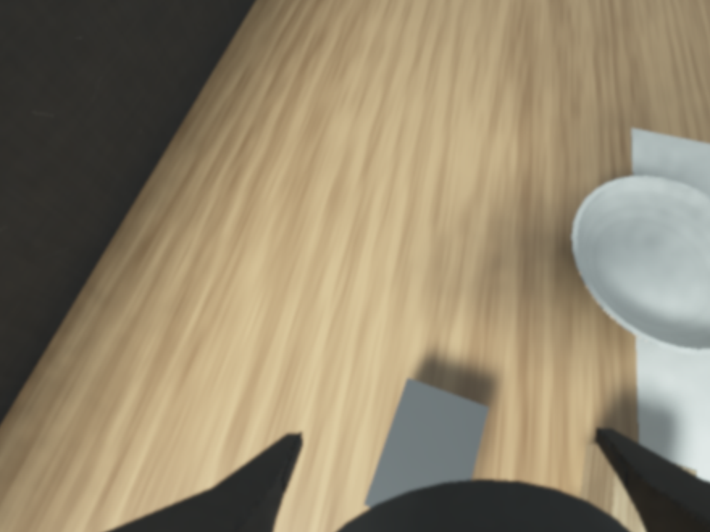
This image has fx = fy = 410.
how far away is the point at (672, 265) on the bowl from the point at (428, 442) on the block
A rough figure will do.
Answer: 8 inches
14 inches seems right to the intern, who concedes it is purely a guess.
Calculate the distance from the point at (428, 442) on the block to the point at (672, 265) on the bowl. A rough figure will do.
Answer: 8 inches
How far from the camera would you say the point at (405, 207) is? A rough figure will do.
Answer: 11 inches
